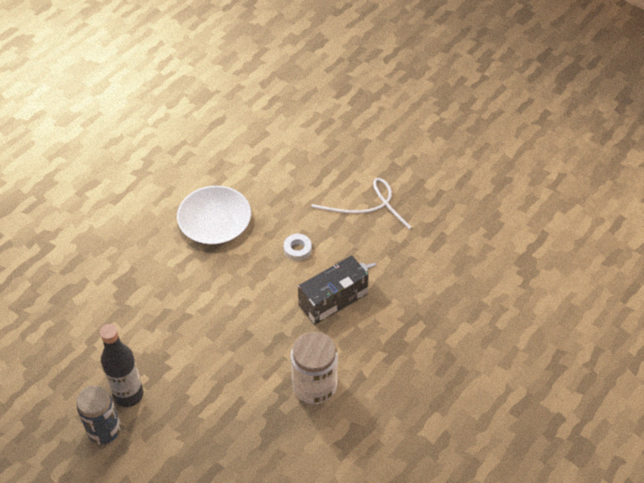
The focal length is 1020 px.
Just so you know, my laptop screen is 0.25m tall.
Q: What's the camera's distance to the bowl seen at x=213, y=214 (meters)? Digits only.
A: 2.25
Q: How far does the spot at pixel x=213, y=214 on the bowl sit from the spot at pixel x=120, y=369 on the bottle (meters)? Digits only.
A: 0.5
